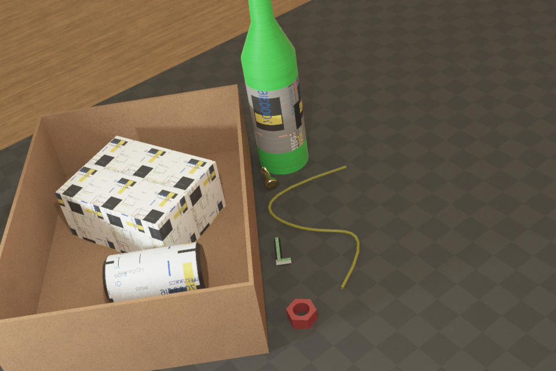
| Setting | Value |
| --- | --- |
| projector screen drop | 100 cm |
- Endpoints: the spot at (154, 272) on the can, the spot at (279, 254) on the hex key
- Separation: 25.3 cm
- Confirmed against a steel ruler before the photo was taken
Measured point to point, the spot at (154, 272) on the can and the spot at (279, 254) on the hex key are 25.3 cm apart.
